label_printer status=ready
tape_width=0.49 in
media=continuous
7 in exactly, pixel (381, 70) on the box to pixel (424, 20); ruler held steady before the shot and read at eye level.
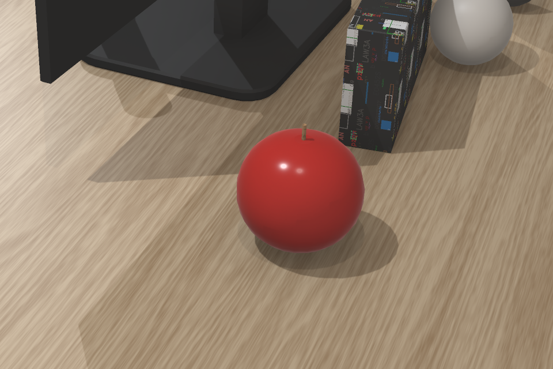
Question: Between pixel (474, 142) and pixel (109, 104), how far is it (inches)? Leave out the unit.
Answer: 14

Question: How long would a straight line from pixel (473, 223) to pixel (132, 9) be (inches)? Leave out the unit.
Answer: 15

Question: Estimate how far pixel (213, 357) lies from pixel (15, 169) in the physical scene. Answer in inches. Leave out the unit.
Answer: 12

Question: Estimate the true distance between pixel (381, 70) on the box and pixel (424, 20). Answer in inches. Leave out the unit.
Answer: 7

